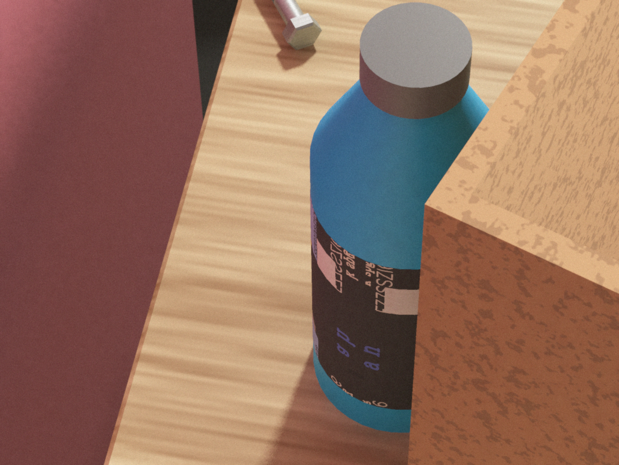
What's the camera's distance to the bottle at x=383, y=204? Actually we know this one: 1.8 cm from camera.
About 51.9 cm, going by the photo. Is 1.8 cm a typo?

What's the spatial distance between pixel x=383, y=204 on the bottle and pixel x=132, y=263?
39.8 cm

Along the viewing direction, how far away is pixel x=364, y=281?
54.6 cm

